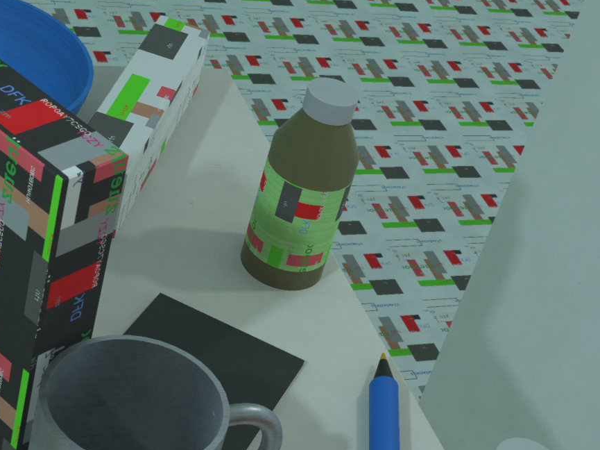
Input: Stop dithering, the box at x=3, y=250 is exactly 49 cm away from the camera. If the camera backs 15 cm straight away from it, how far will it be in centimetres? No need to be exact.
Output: 64 cm
